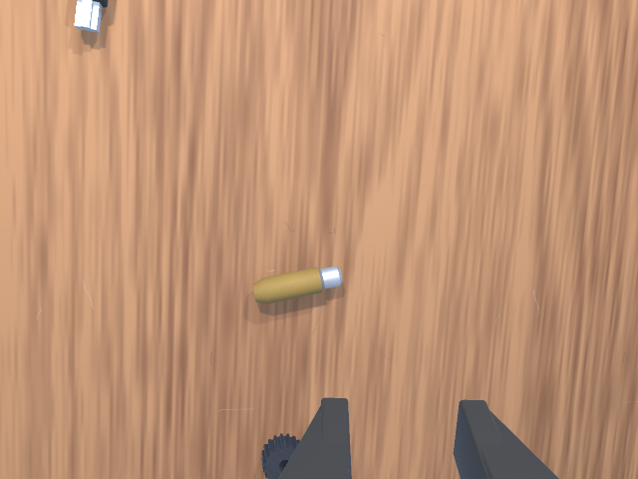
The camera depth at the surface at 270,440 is 14 inches.
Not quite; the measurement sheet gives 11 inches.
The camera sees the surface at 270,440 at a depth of 11 inches.
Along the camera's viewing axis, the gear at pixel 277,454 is 10.6 inches out.
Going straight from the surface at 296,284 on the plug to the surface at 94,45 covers 5.6 inches.
